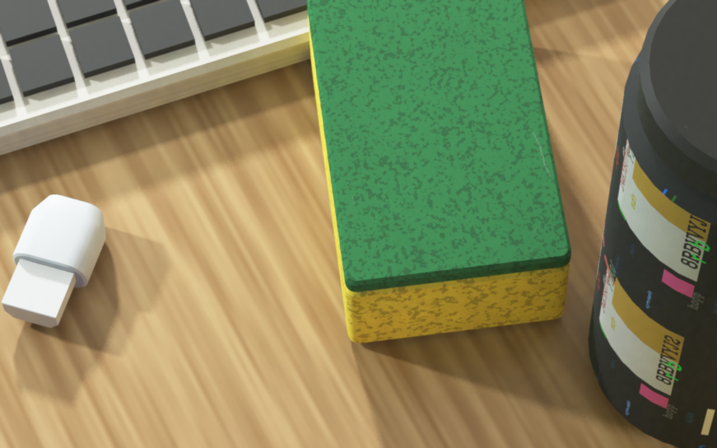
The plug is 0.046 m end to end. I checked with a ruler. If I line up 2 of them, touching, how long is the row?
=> 0.092 m.
